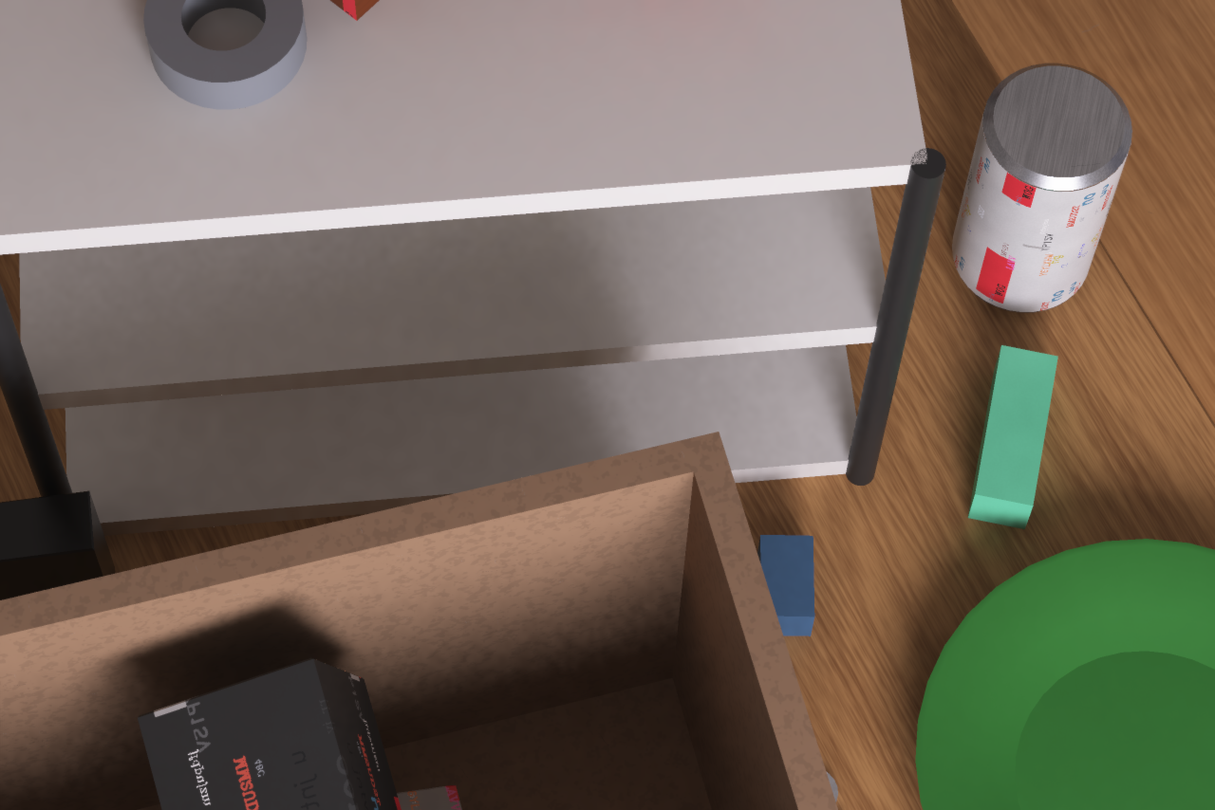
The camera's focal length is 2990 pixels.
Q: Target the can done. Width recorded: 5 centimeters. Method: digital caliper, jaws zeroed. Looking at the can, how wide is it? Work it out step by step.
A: Real span ≈ 5.0 cm, as given
No estimate is needed, so the answer is 5.0 cm.
